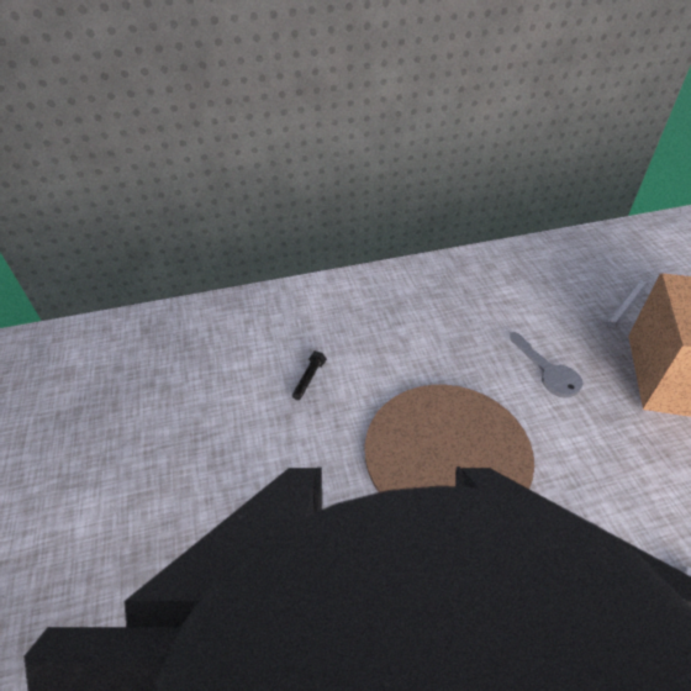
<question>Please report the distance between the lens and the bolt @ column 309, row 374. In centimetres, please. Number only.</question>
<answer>31.4</answer>
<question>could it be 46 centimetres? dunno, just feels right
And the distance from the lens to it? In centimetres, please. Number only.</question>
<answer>31.4</answer>
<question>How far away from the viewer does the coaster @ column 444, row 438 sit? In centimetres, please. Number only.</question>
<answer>28.5</answer>
